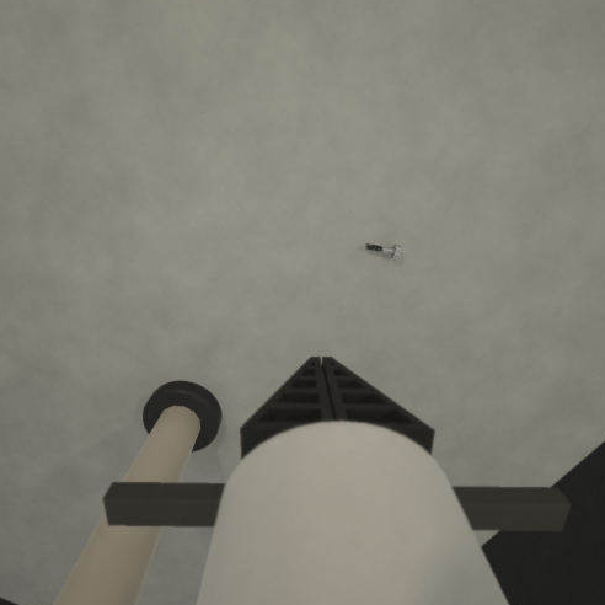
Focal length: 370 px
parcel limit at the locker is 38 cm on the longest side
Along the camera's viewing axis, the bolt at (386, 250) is 36.1 cm out.
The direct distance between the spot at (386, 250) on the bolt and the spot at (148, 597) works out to 63.2 cm.
